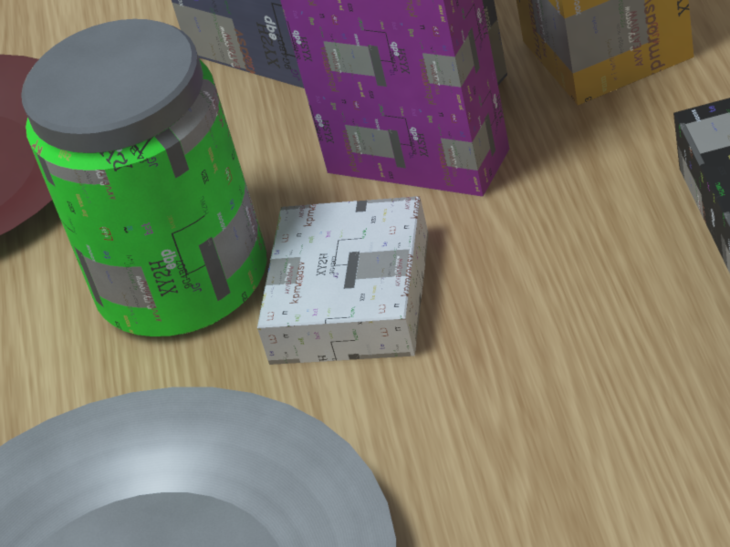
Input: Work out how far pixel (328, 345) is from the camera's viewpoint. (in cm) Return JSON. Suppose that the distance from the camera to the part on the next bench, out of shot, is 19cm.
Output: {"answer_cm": 88.7}
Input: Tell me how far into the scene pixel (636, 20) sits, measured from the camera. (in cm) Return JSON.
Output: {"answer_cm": 97.5}
